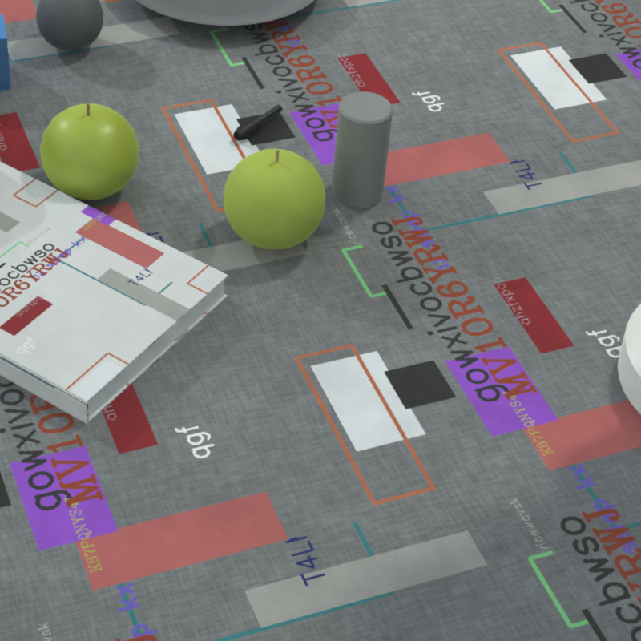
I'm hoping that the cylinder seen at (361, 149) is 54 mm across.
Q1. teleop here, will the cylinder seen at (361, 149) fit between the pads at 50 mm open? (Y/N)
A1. Y

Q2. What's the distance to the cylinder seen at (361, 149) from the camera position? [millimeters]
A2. About 1207 mm.

